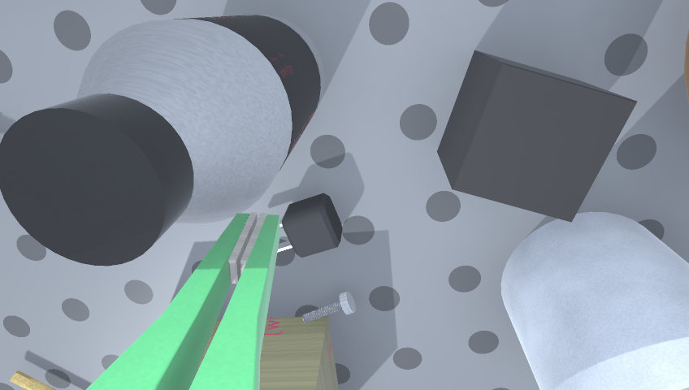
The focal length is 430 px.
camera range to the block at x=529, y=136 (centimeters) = 15
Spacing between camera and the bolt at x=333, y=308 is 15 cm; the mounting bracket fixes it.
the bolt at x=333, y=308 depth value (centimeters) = 15
